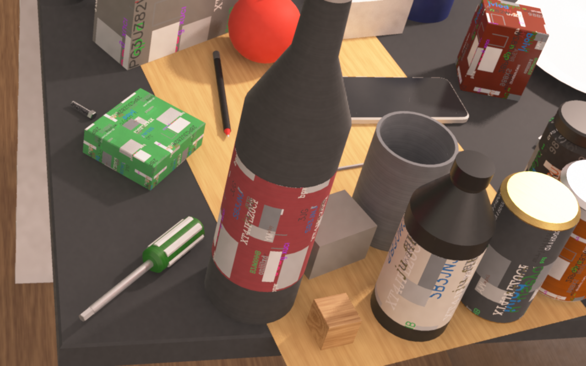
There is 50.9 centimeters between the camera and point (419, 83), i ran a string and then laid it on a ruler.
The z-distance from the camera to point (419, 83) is 50.9 centimeters.
